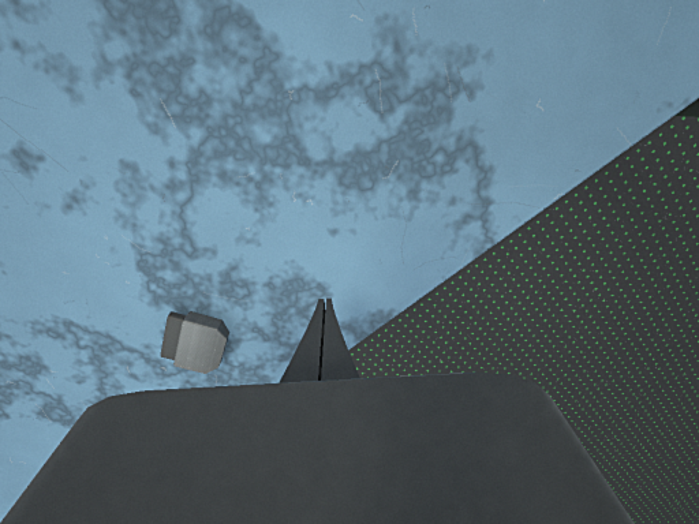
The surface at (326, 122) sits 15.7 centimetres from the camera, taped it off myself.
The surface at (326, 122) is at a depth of 15.7 centimetres.
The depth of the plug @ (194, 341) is 19.5 centimetres.
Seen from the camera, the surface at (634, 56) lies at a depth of 14.9 centimetres.
